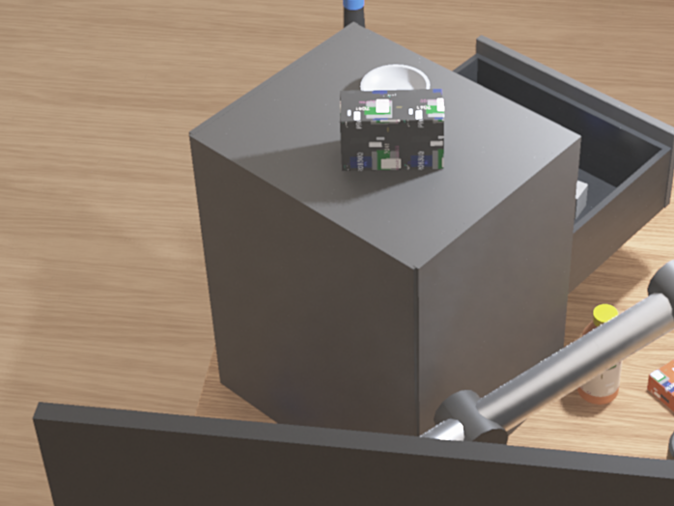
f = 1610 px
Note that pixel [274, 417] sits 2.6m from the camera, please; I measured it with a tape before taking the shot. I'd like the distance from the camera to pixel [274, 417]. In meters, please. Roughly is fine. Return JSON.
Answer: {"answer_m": 2.6}
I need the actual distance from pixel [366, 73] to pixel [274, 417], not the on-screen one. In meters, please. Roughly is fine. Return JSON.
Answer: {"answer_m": 0.6}
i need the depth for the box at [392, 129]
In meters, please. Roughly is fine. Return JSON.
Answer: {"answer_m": 2.2}
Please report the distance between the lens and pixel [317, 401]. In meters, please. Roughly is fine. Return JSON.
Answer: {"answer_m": 2.5}
